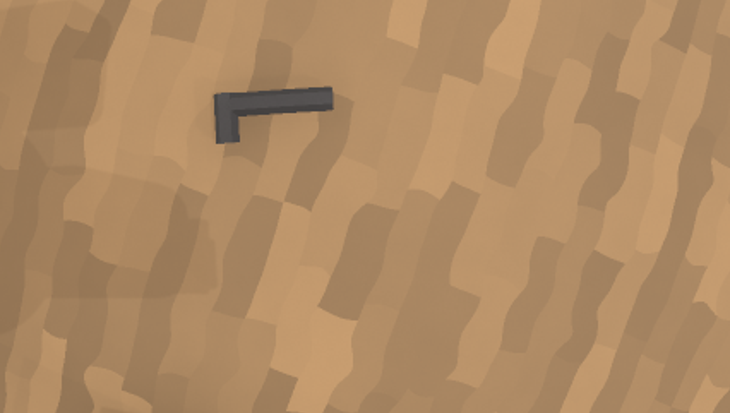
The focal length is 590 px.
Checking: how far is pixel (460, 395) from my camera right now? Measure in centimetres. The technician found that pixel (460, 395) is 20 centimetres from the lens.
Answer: 20 centimetres
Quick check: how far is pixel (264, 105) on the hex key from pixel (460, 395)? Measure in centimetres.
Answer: 12 centimetres
